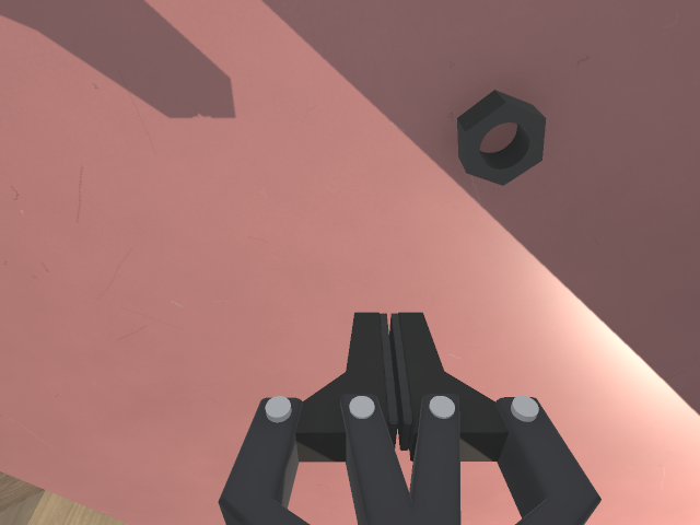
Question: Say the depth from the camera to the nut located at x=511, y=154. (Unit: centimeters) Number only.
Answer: 11.8

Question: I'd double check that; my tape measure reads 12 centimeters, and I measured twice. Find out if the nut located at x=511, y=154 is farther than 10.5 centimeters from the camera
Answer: yes

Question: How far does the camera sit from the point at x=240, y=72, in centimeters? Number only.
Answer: 11.2

